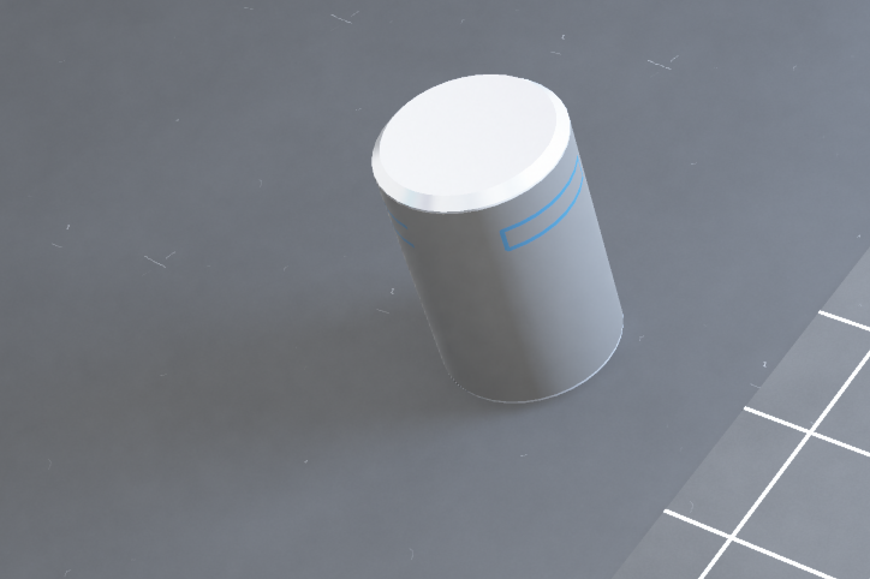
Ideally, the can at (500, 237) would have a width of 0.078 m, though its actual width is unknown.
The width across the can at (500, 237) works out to 0.072 m.
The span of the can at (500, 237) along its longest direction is 0.126 m.
